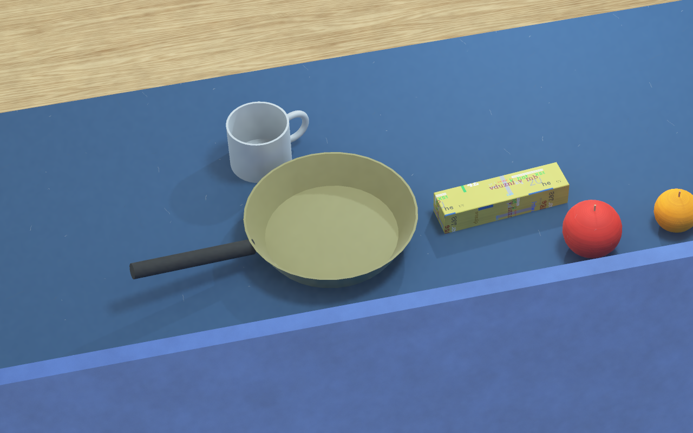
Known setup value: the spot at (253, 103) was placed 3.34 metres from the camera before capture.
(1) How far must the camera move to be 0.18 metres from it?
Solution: That comes to 3.16 metres.
